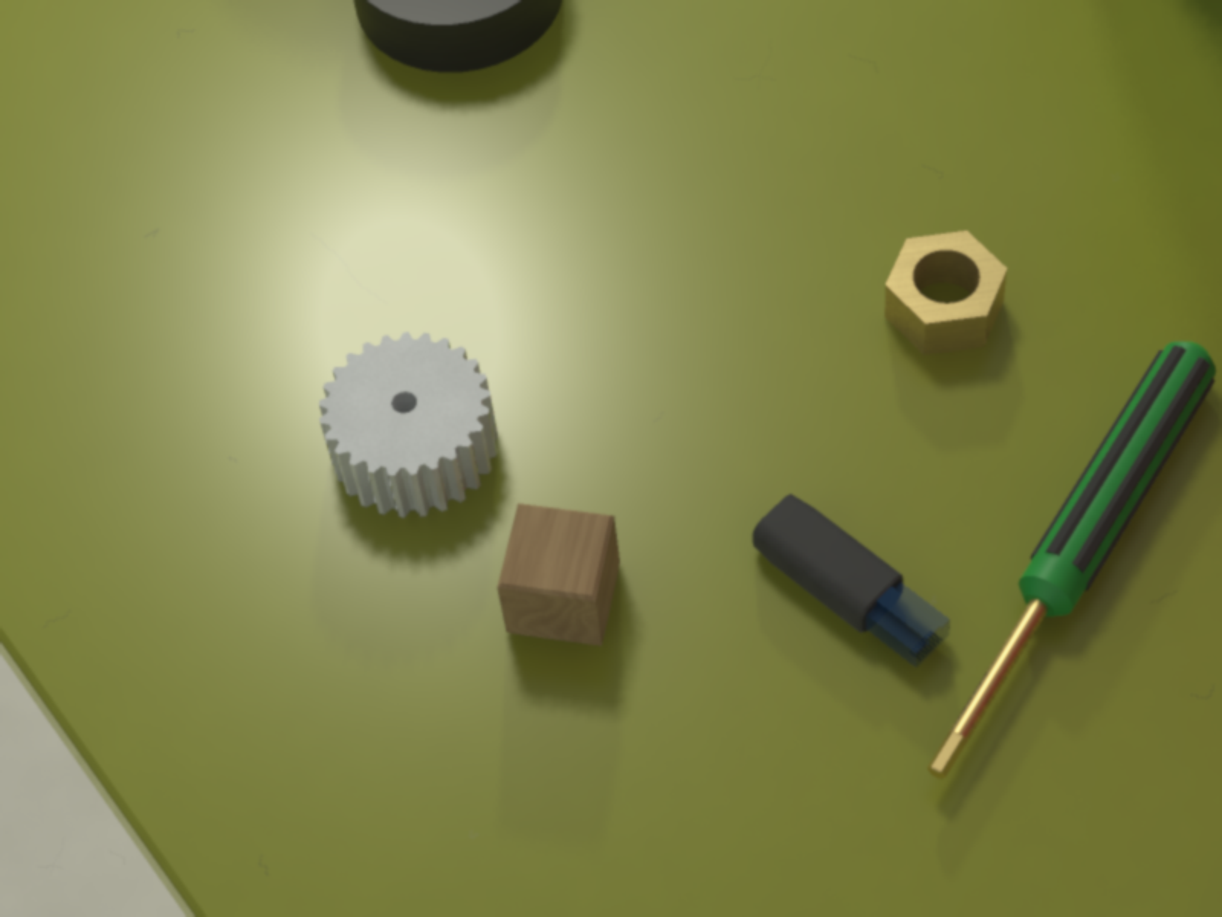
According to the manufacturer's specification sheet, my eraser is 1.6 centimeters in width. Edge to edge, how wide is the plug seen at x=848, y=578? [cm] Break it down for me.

Distance ≈ 59.6 cm
Endpoints: (829, 609), (872, 553)
Size in the image = sqrt((872 - 829)^2 + (609 - 553)^2) = 71 px
Focal length ≈ 2630 px
Real size = distance * size in the image / focal length = 59.6 * 71 / 2630 = 1.6 cm
